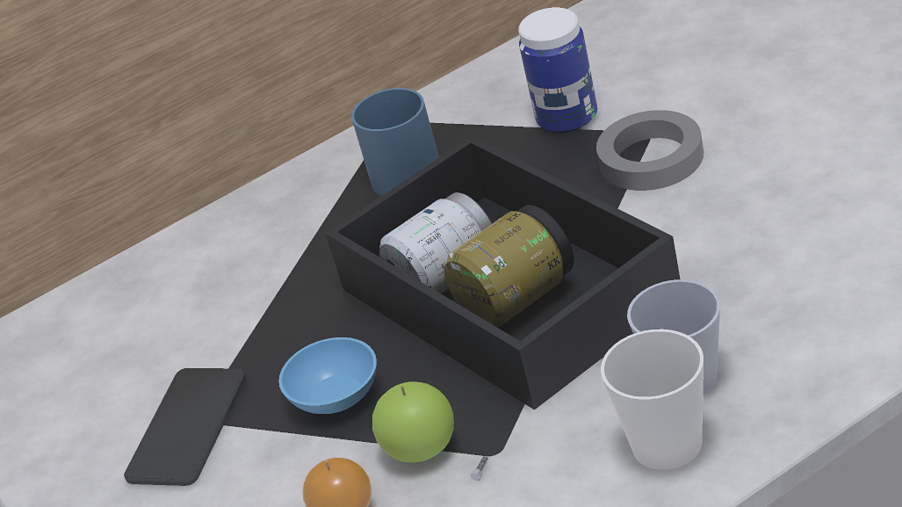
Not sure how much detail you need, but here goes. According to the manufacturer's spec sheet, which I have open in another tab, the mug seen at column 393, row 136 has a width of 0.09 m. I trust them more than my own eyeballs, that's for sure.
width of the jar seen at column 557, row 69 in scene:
0.08 m.
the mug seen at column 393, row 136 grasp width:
0.09 m.
